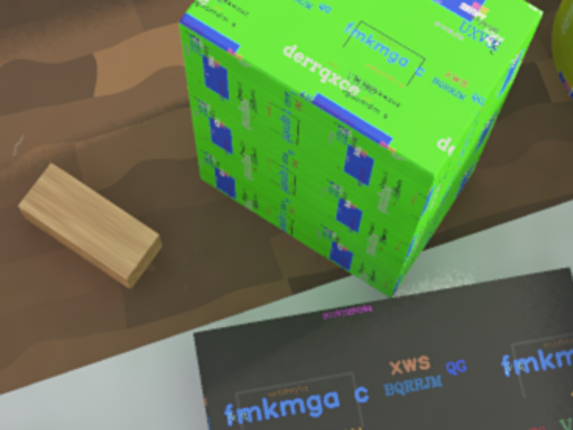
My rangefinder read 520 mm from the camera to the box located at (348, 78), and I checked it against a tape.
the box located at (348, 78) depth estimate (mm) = 520
